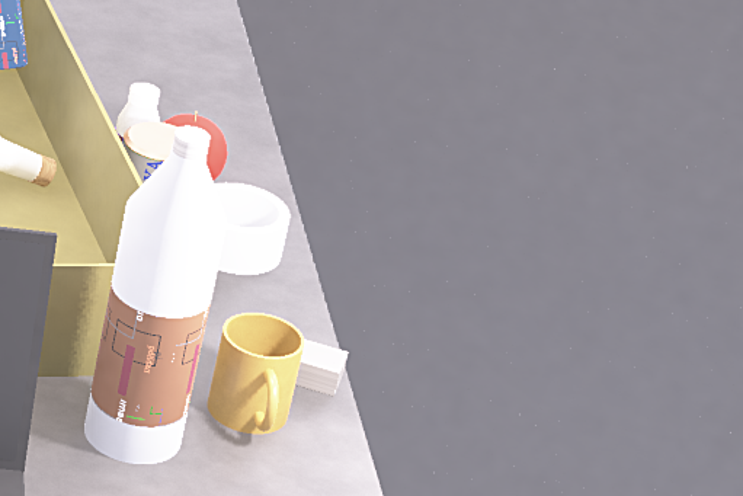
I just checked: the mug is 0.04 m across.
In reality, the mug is 0.04 m wide.
